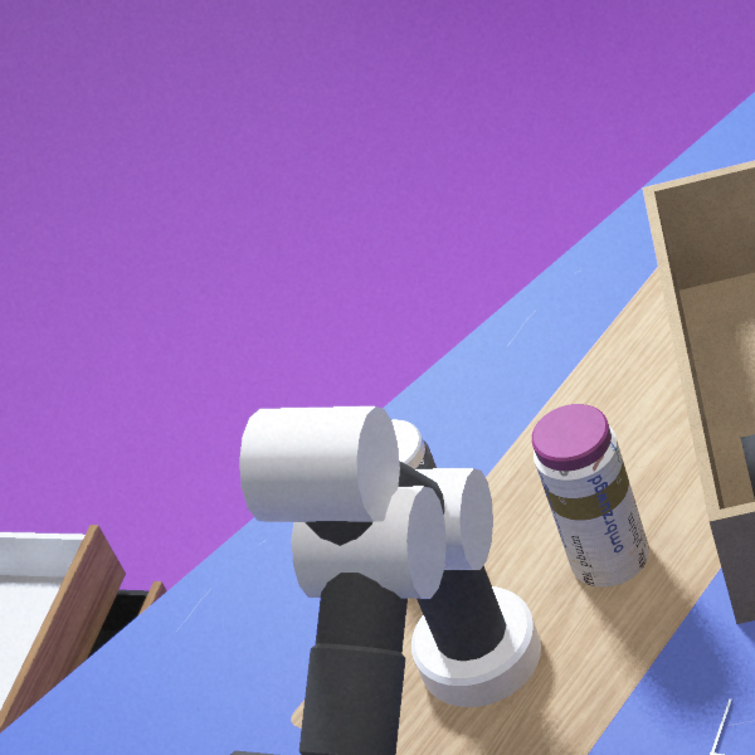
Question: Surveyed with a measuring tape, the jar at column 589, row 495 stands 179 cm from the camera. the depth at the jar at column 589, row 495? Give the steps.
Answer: Depth ~ 179.0 cm (your figure)
Answer: 179.0 cm
